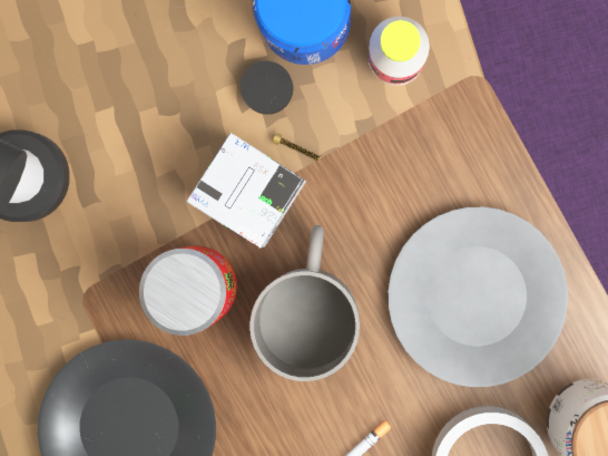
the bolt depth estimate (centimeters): 135
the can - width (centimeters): 6
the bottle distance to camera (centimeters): 123
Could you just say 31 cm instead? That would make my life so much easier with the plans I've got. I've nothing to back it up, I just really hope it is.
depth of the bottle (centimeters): 123
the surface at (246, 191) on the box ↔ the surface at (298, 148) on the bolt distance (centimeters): 9
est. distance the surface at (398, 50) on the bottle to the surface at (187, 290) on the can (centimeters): 24
